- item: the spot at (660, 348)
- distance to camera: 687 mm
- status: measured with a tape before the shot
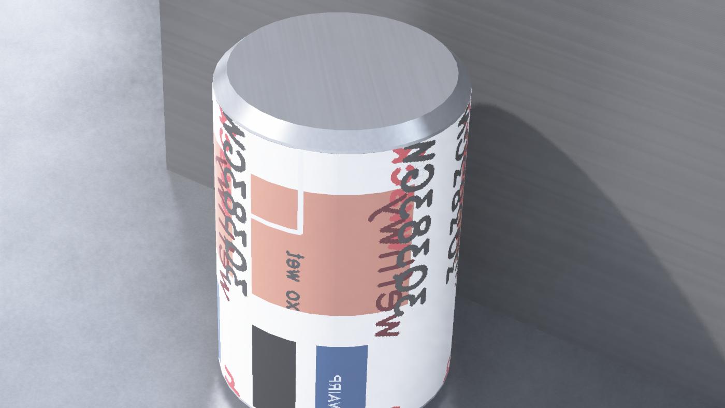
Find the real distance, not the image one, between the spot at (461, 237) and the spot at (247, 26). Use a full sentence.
The vector from the spot at (461, 237) to the spot at (247, 26) has a length of 132 mm.
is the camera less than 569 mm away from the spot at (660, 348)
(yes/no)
no
